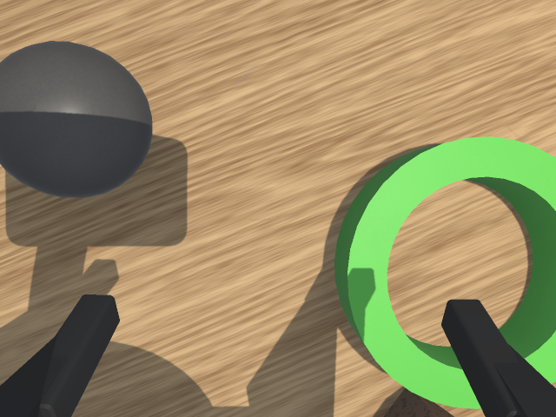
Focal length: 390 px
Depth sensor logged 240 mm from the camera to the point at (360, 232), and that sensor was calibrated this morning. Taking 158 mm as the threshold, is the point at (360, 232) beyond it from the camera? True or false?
true
